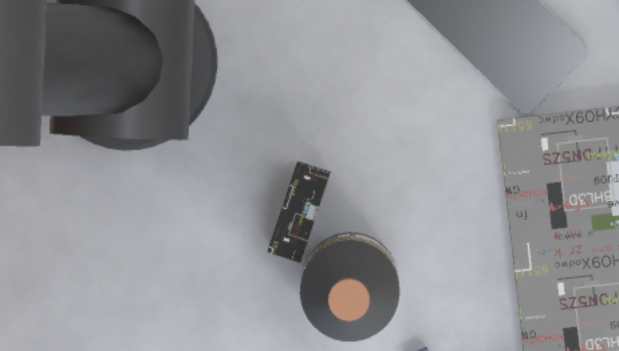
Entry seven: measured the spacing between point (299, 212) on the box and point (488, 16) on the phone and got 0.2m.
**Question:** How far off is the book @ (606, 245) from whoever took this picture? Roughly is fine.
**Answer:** Depth: 3.1m.

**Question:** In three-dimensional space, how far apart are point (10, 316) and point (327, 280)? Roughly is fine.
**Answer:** 0.3m

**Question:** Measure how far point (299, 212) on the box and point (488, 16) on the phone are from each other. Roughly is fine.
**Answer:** It comes to 0.2m.

